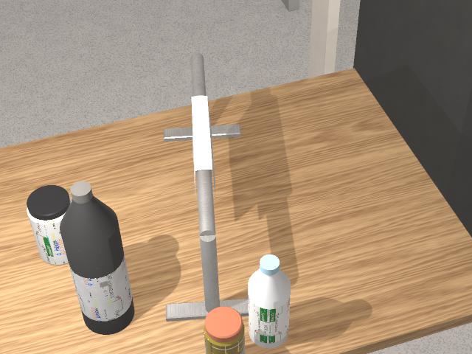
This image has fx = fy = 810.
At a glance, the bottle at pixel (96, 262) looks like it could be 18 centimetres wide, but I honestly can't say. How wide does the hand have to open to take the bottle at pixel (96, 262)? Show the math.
Depth: about 125.5 cm
Opposite edges: (69, 262), (123, 252)
Span in the image = sqrt((123 - 69)^2 + (262 - 252)^2) = 55 px
Real span = depth * span in the image / focal length = 125.5 * 55 / 810 = 8.5 cm
